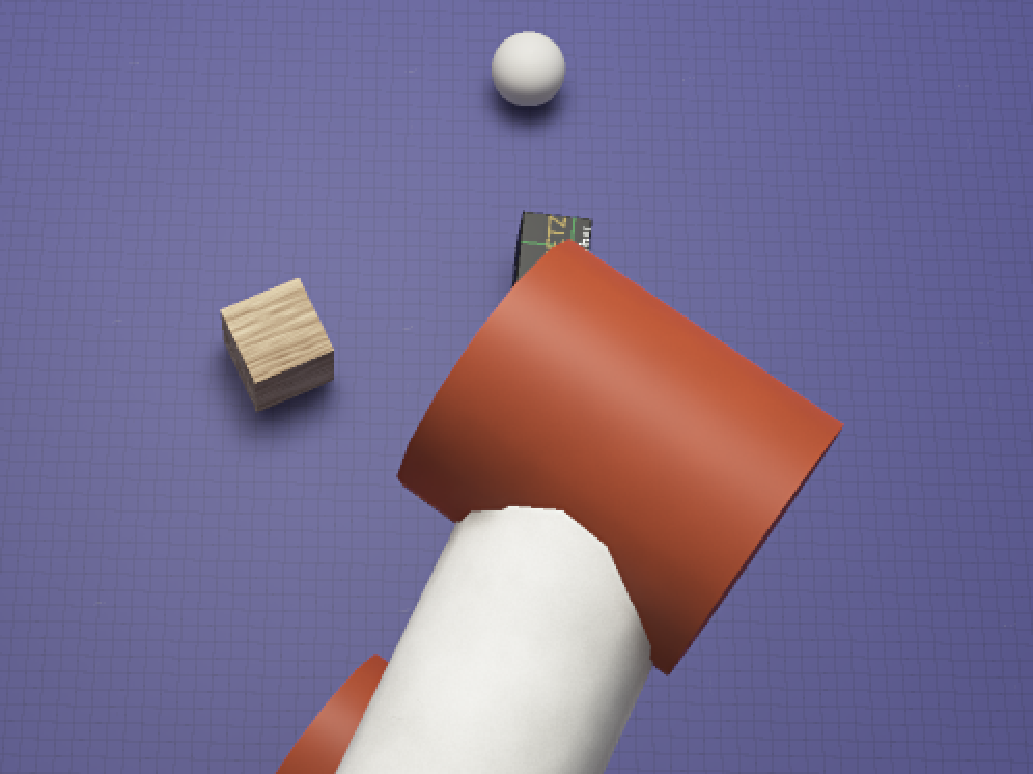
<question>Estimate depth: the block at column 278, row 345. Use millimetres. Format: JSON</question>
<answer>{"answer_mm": 1155}</answer>
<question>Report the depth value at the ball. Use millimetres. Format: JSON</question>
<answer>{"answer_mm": 1222}</answer>
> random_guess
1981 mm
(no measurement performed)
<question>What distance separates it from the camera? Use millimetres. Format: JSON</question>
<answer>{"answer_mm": 1222}</answer>
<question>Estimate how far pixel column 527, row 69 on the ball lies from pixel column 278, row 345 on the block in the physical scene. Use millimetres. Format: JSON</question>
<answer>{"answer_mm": 206}</answer>
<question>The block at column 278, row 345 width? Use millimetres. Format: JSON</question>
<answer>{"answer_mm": 47}</answer>
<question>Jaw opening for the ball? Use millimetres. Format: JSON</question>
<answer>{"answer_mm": 39}</answer>
